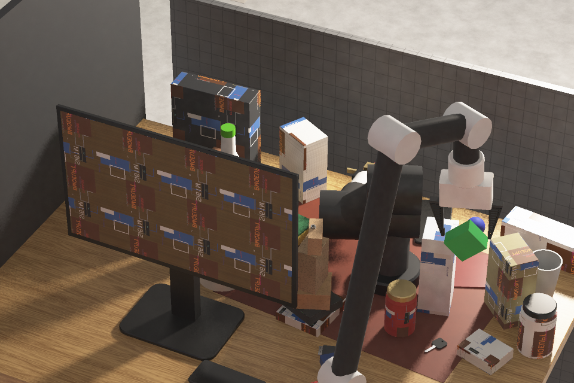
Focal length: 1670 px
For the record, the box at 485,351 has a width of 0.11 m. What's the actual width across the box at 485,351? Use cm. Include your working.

Physical span: about 11.0 cm, as given
No estimate is needed, so the answer is 11.0 cm.
